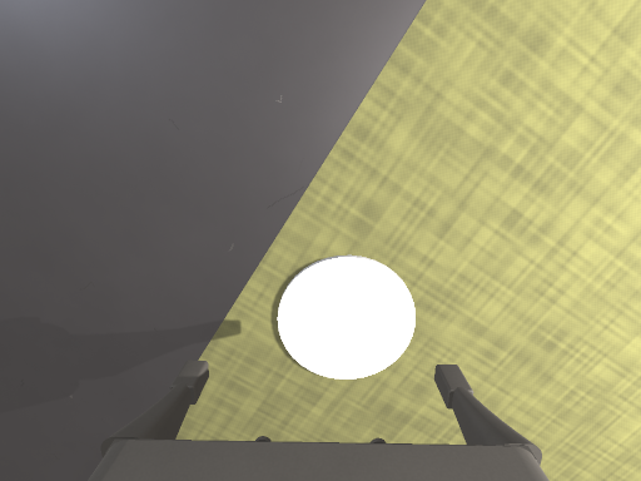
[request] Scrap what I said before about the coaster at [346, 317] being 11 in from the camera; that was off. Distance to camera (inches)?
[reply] 9.7 in
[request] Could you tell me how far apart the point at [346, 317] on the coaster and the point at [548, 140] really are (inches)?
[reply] 6.7 in
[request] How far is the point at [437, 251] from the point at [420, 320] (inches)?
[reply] 2.1 in
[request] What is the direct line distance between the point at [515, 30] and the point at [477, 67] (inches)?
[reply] 1 in
